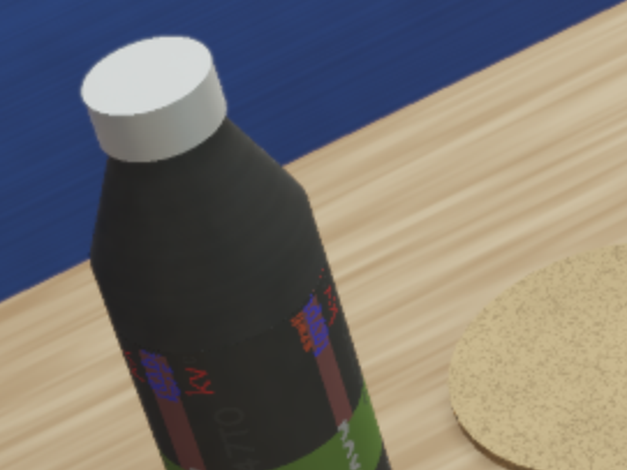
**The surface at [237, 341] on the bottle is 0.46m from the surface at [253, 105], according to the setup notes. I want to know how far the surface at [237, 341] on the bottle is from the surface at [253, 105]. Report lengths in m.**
0.46m.

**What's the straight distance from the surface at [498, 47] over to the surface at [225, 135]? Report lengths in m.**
Roughly 0.51m.

